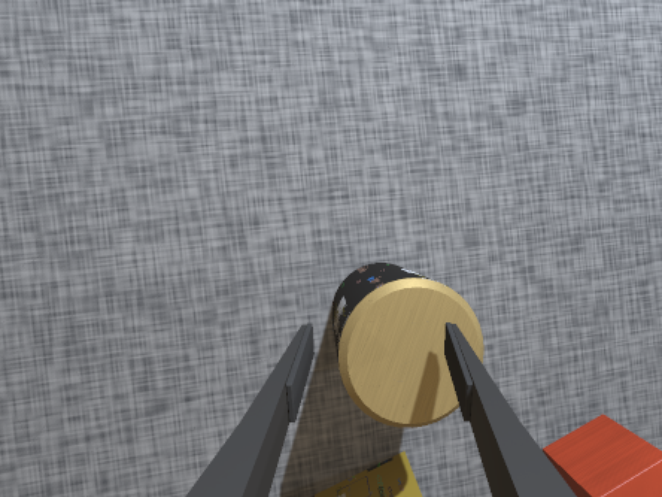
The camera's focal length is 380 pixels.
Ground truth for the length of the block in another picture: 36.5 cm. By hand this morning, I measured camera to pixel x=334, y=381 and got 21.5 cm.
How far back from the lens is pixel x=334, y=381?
21.5 cm.
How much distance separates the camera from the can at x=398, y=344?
13.3 cm.
